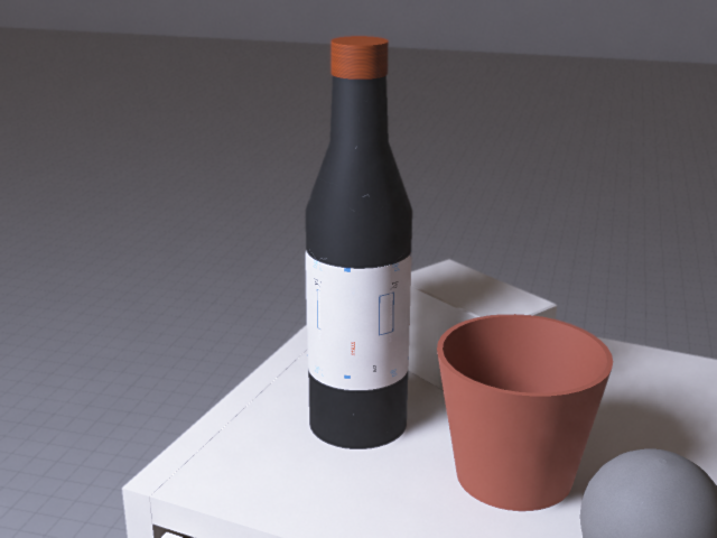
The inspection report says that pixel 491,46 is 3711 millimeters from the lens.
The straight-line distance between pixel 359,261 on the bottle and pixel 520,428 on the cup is 132 millimeters.
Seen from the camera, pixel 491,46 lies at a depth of 3711 millimeters.
